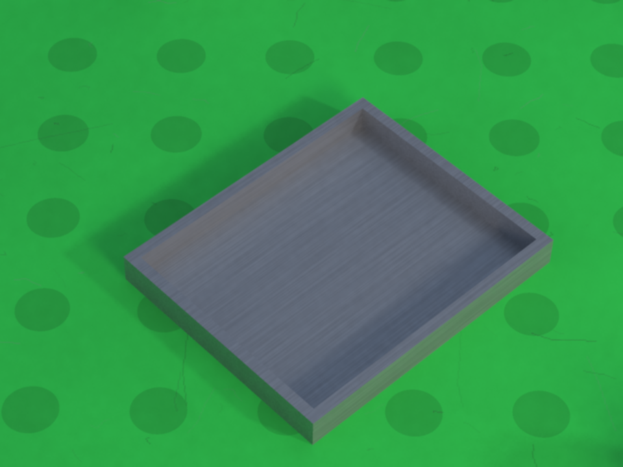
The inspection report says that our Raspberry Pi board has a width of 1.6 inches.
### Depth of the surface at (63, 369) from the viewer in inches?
30.3 inches

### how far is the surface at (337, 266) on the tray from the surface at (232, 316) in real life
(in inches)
2 inches

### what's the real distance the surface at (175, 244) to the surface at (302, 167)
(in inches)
2.9 inches

